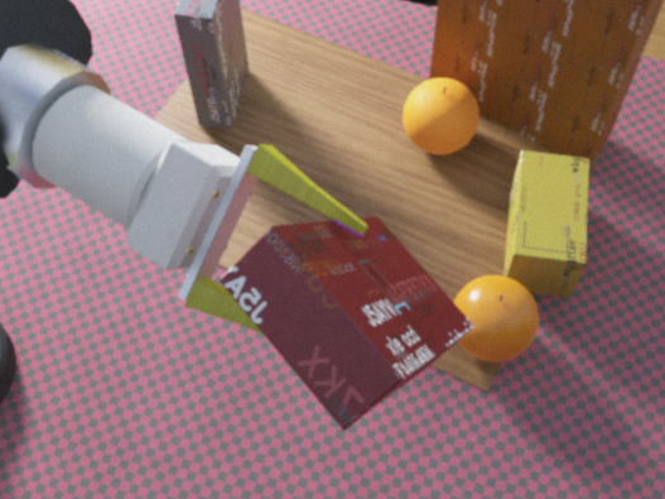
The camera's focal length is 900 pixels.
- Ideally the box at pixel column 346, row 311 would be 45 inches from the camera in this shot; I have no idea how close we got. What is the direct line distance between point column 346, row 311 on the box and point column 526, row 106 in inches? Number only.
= 24.3
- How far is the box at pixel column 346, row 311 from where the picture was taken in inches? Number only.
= 15.4
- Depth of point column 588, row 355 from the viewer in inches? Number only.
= 33.6
